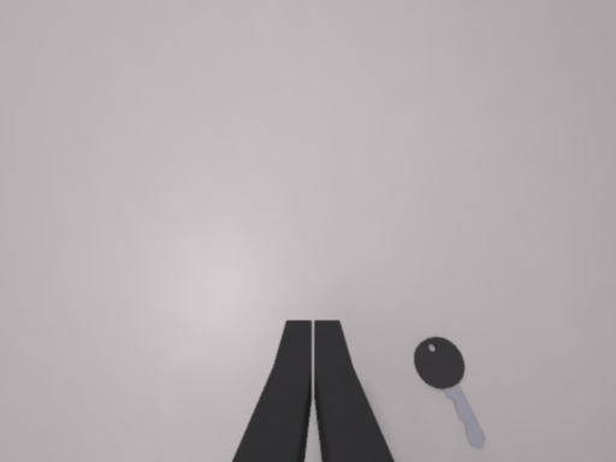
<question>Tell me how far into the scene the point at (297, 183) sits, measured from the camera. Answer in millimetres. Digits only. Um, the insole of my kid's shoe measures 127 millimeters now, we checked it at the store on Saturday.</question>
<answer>232</answer>
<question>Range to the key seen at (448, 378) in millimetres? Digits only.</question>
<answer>176</answer>
